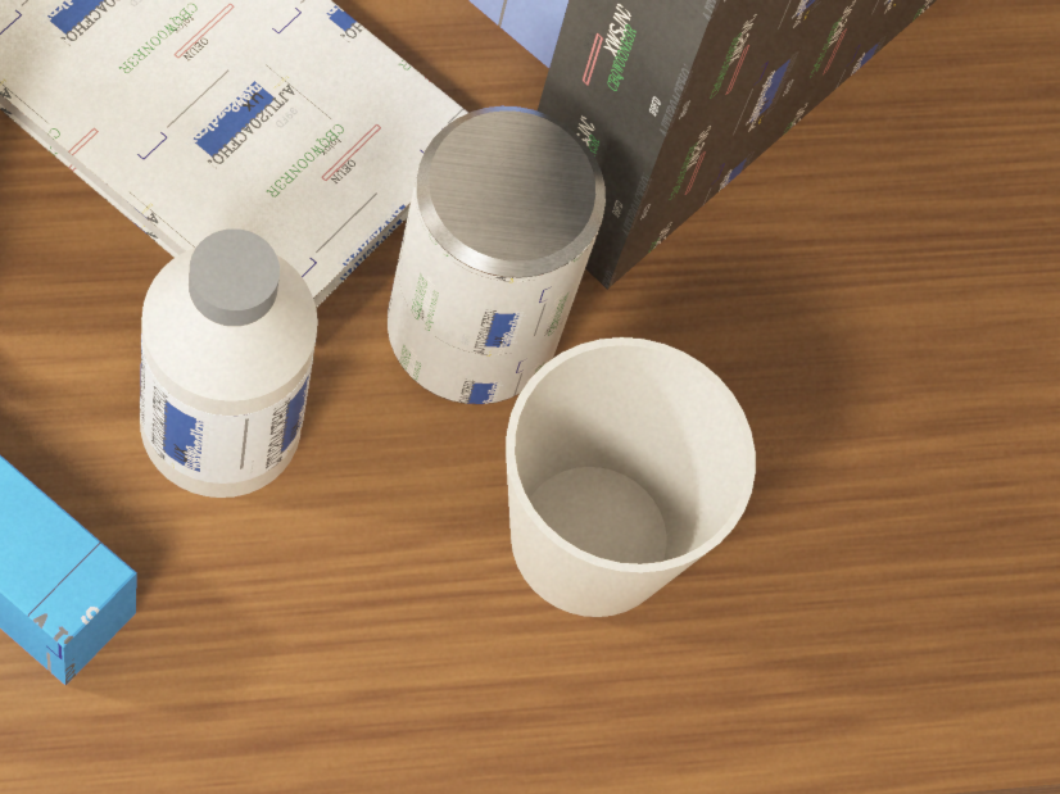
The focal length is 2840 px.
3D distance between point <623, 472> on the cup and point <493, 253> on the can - 137 mm
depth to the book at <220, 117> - 1097 mm
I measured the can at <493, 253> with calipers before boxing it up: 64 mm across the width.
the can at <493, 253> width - 64 mm
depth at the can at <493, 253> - 966 mm
